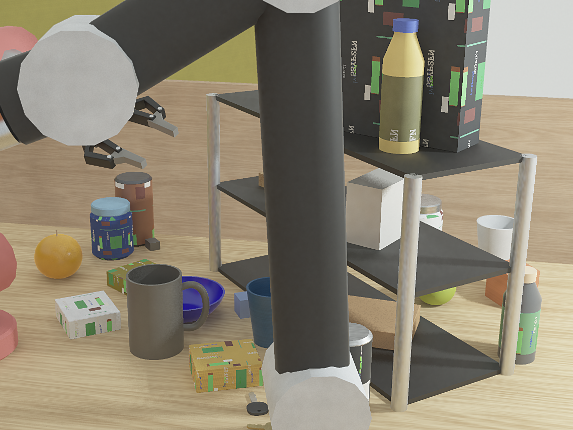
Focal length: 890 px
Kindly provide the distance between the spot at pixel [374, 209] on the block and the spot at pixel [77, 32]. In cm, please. 53.7 cm.
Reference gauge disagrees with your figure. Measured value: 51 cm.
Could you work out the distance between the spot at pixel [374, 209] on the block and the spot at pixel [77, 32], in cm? 51 cm.
